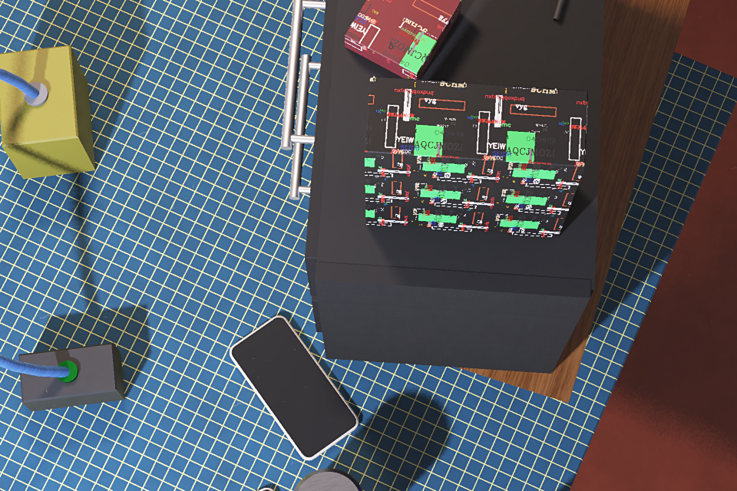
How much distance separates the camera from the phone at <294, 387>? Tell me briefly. Estimated at 1.77 m.
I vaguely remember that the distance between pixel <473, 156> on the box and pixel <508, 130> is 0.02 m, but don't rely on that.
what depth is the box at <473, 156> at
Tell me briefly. Approximately 1.28 m.
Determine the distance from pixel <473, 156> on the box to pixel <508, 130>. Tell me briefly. They're about 0.03 m apart.
